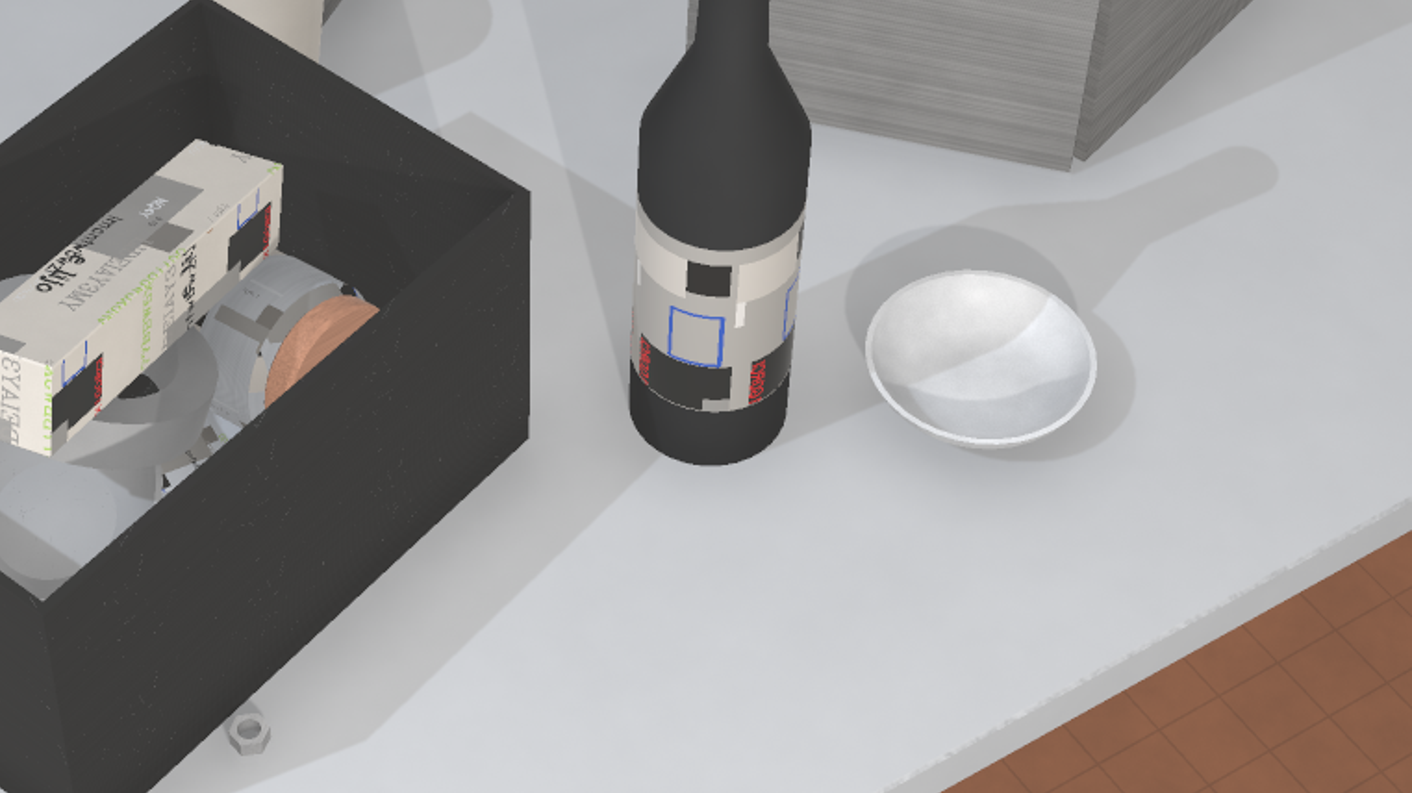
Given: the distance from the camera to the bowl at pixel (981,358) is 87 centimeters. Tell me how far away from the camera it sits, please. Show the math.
Depth: about 87.0 cm (as stated)
Answer: 87.0 cm
